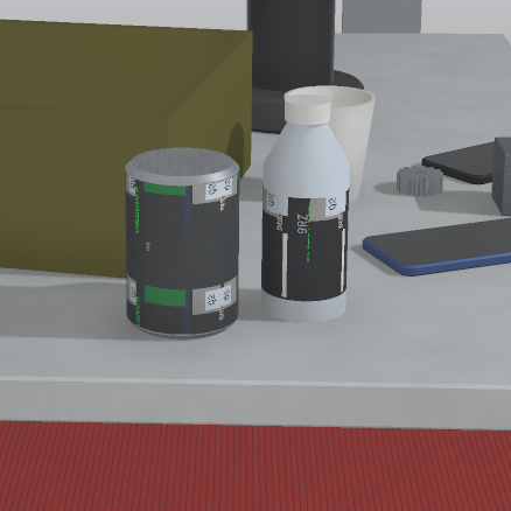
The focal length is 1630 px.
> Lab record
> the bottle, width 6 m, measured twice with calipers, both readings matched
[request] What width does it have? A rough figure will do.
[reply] About 6cm, going by the photo. Is 6 m a typo?
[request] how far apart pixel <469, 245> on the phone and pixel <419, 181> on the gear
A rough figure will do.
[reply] around 15cm
